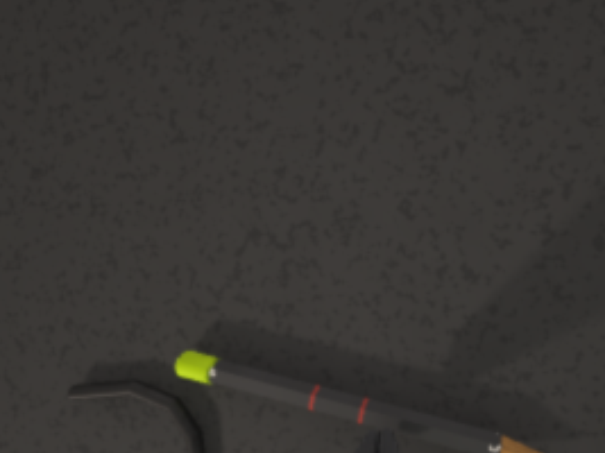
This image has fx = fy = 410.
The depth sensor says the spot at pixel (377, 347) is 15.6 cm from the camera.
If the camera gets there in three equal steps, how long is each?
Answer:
5.2 cm
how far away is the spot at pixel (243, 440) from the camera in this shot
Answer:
approx. 17.5 cm
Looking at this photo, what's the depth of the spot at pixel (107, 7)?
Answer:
approx. 21.3 cm
